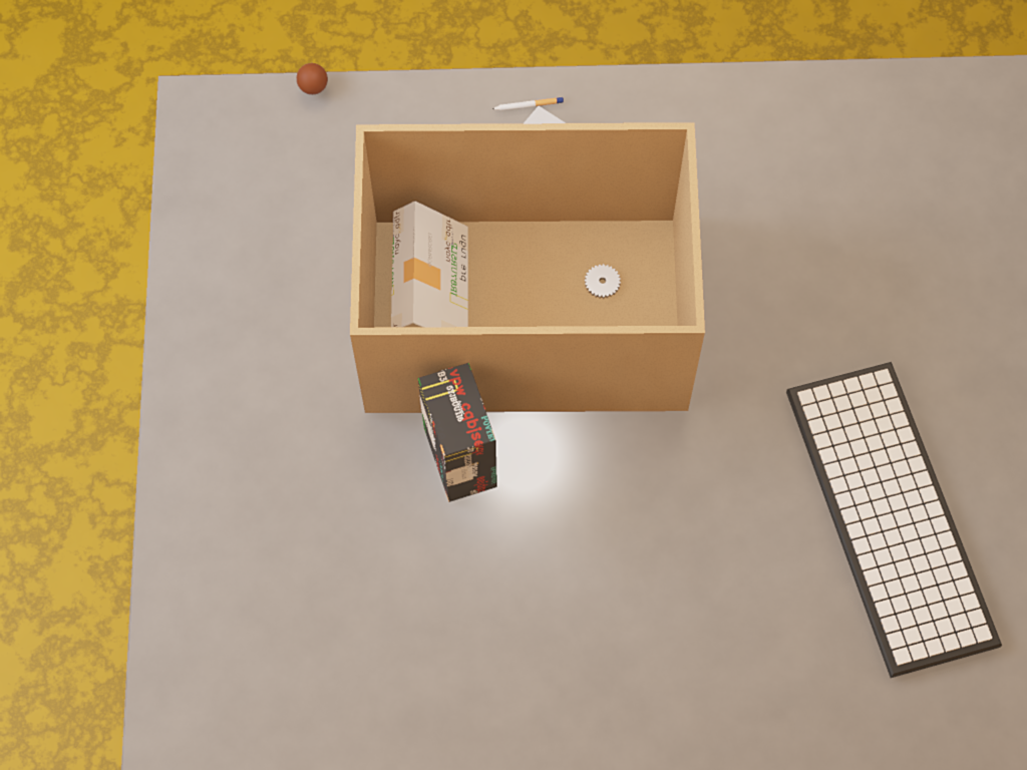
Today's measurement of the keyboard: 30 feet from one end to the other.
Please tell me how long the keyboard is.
30 feet can't be right. It looks like about 1.2 feet.
